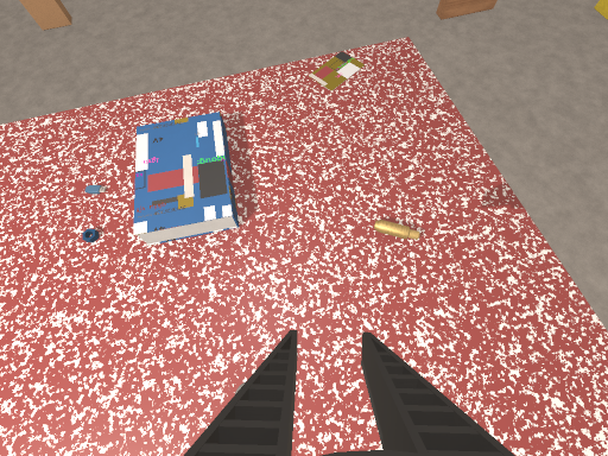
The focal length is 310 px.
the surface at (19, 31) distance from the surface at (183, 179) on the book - 246.2 centimeters
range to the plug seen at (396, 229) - 38.7 centimeters
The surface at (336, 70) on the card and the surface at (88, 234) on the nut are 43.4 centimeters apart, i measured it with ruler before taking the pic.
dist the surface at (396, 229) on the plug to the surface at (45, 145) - 51.3 centimeters
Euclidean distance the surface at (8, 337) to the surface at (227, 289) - 24.2 centimeters
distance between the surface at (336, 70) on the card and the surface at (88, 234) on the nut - 43.4 centimeters
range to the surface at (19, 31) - 182.7 centimeters
